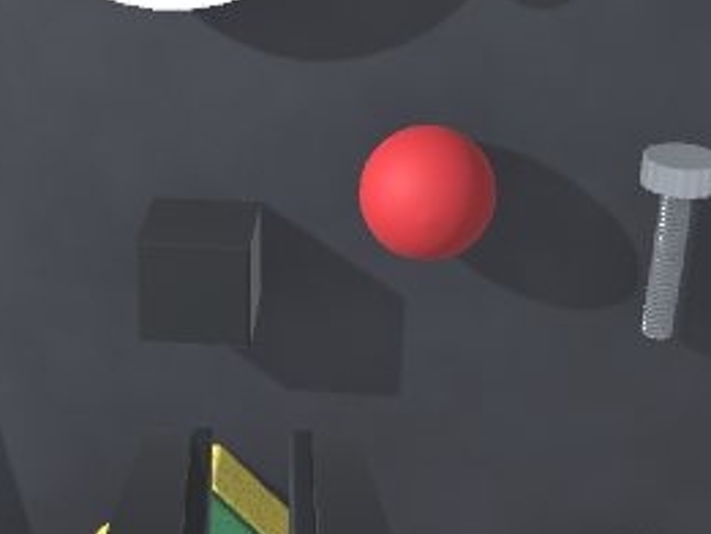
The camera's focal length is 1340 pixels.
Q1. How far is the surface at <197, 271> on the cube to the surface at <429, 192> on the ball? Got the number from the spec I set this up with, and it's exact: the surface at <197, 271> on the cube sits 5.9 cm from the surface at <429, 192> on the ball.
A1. 5.9 cm

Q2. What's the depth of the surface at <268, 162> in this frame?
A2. 33.8 cm

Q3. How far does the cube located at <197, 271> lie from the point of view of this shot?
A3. 32.2 cm

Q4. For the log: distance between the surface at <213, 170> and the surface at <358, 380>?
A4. 7.1 cm

